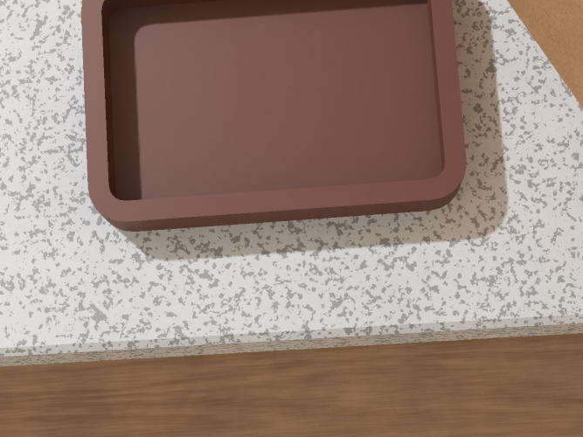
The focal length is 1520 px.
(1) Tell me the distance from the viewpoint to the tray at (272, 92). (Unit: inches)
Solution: I'd say 15.3 inches.
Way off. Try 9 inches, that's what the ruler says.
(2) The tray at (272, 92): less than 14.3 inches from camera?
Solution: Yes
